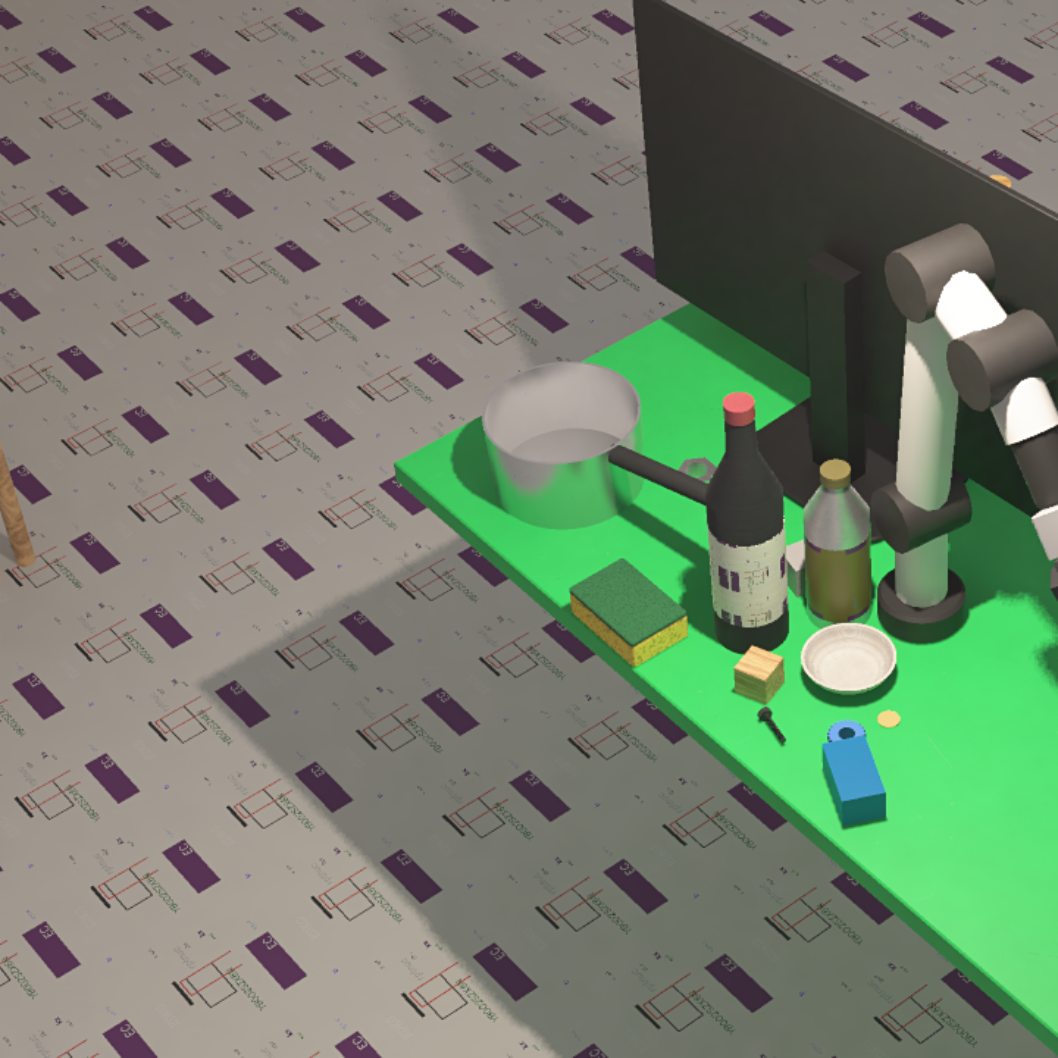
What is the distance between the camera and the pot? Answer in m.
2.97
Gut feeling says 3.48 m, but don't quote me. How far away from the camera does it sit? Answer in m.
2.97
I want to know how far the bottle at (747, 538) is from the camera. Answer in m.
2.6
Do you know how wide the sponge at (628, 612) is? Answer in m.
0.08
